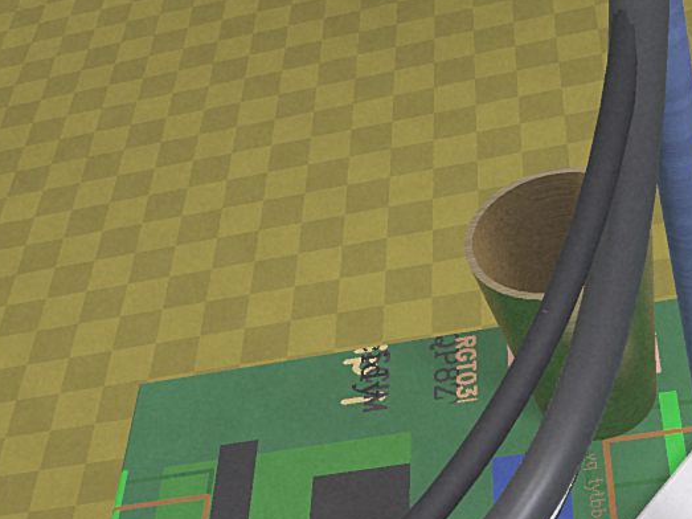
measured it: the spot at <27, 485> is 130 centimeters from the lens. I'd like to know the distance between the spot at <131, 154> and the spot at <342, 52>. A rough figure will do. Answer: It comes to 29 centimeters.
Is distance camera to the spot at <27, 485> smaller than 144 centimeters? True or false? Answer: true
